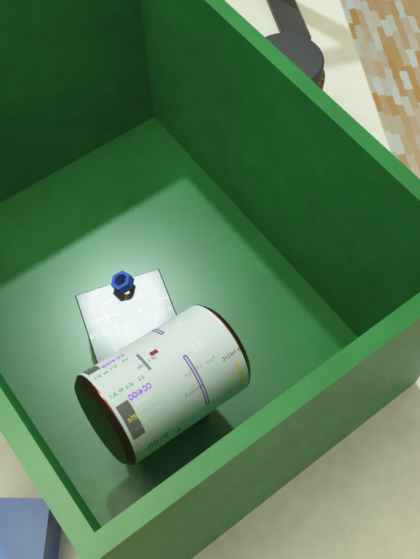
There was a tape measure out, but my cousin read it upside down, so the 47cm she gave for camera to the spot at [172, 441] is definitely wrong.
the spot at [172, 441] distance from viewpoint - 60.5cm
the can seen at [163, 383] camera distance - 48.6cm
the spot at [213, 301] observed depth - 66.9cm
